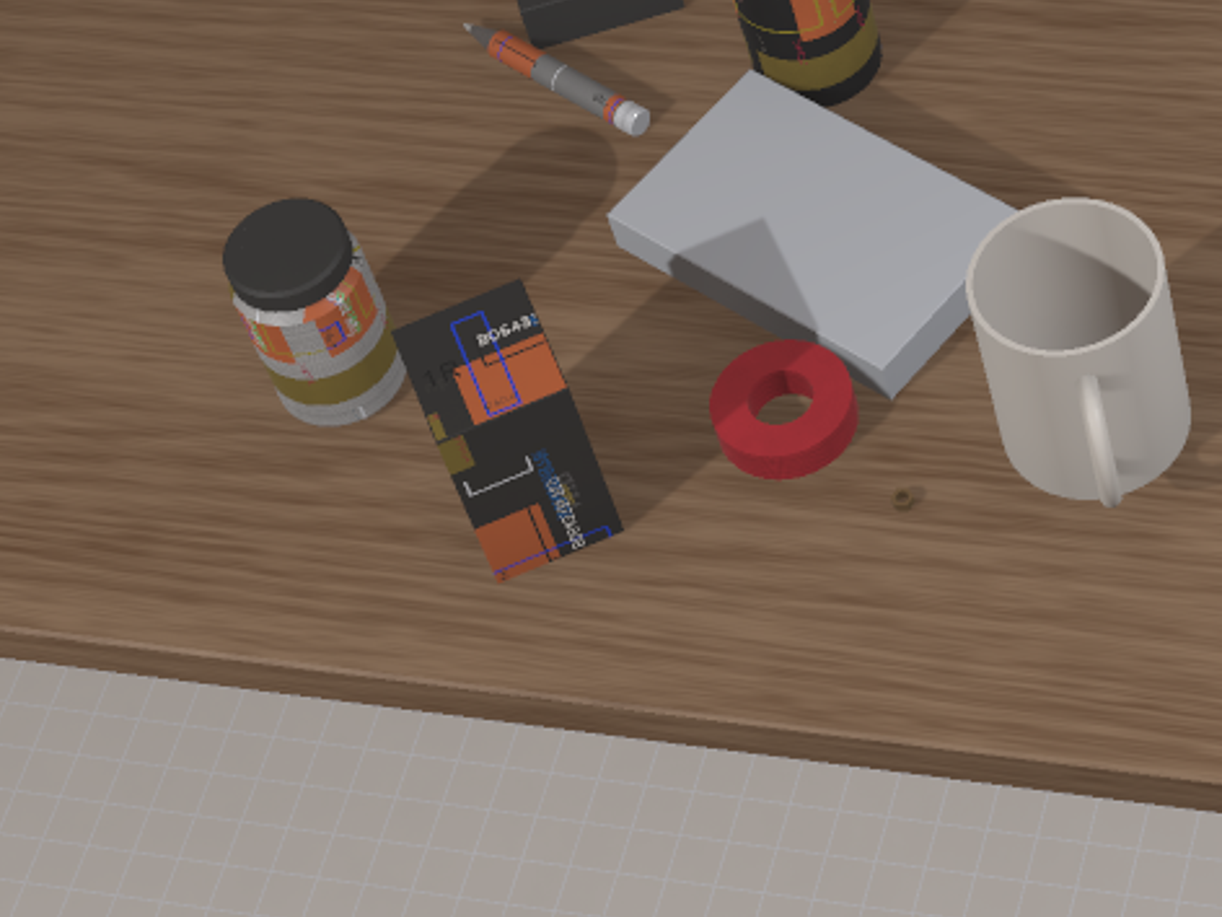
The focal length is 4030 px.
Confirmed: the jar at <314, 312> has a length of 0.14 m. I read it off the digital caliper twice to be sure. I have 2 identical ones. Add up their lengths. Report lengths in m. 0.28 m.
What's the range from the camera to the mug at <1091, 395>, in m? 2.17 m.
